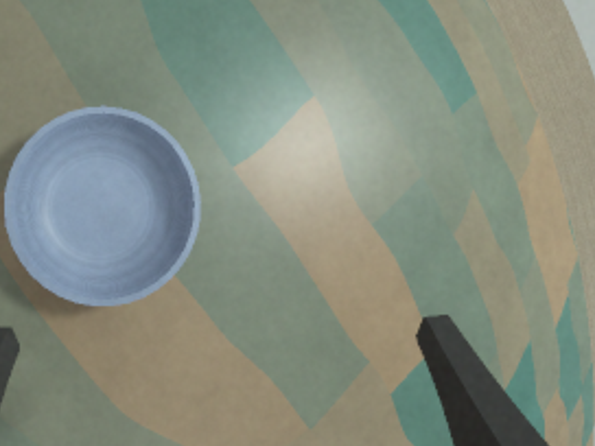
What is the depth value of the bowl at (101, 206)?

About 17.4 centimeters

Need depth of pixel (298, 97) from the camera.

About 24 centimeters

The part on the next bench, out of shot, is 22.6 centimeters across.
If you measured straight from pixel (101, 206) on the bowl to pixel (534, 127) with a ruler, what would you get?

About 43.9 centimeters

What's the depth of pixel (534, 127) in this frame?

About 41.8 centimeters

